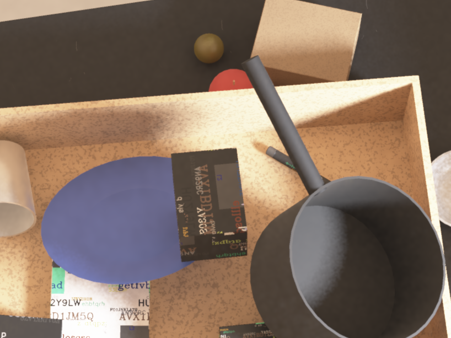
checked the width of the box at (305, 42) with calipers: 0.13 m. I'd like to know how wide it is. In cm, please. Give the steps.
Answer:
Actual size ≈ 13.0 cm (as stated)
So the width is 13.0 cm.
